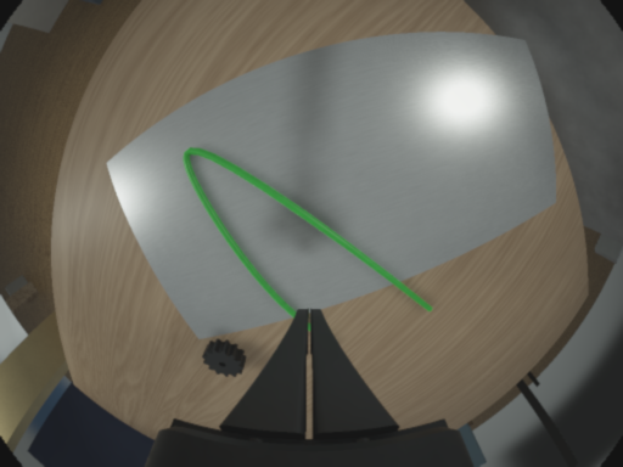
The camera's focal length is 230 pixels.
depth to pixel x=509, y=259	205 mm.
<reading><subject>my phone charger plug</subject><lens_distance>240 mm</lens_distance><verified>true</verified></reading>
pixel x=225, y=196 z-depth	174 mm.
